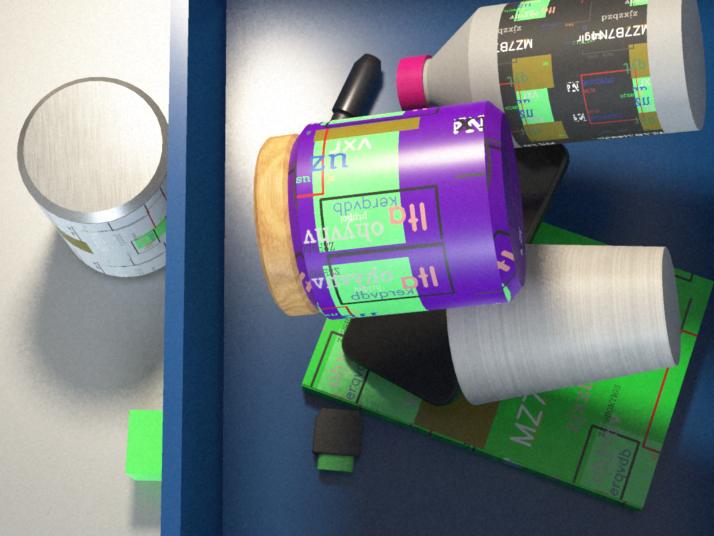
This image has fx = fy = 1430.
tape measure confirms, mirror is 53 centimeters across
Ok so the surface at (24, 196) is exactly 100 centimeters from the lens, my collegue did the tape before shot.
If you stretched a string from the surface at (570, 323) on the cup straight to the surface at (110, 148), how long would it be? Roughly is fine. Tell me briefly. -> Straight line: 29 centimeters.
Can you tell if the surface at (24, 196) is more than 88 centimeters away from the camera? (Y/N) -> Y.
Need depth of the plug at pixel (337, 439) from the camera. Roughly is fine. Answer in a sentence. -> It's 94 centimeters away.
